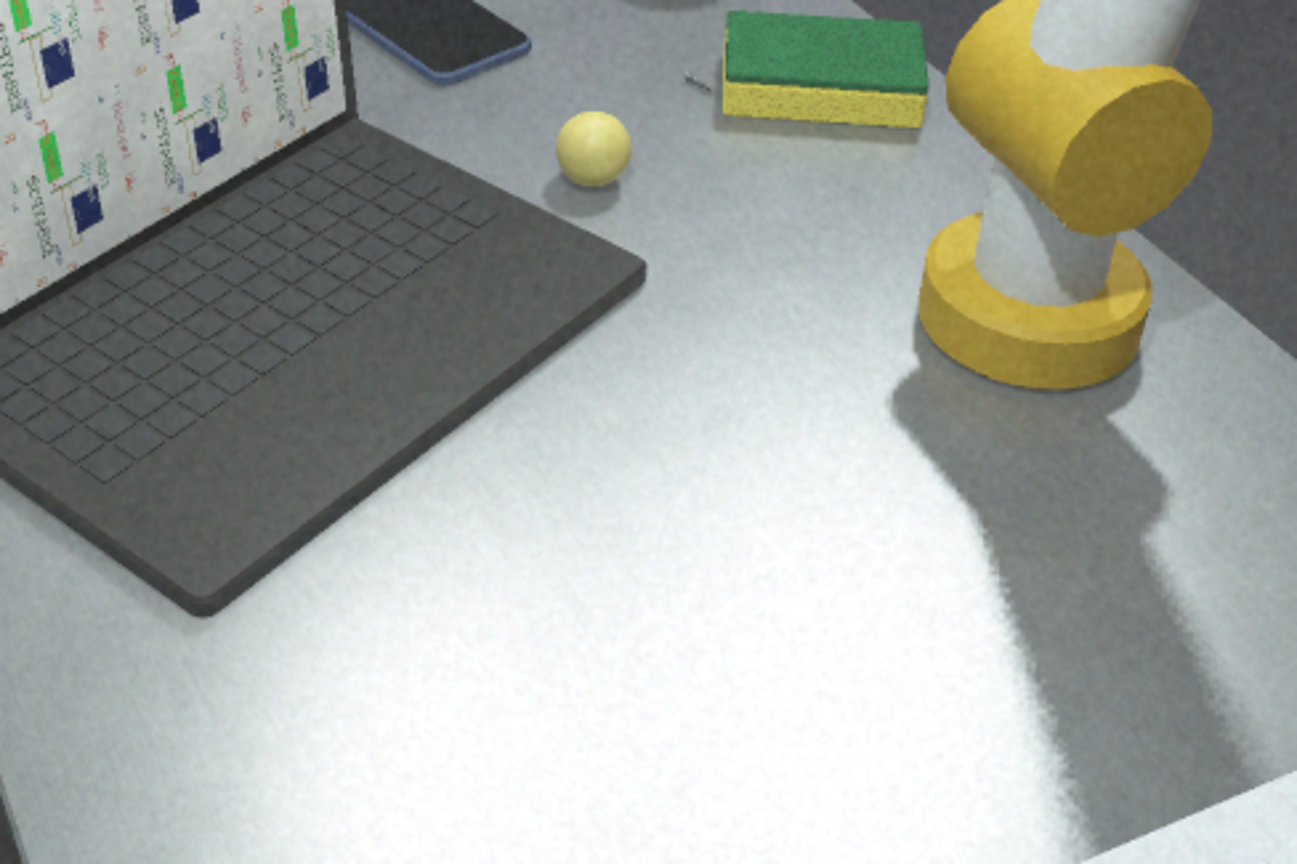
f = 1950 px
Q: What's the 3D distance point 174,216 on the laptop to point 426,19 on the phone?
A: 9.8 inches
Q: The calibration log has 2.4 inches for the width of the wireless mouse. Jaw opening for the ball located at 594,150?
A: 1.5 inches
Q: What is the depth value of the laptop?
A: 39 inches
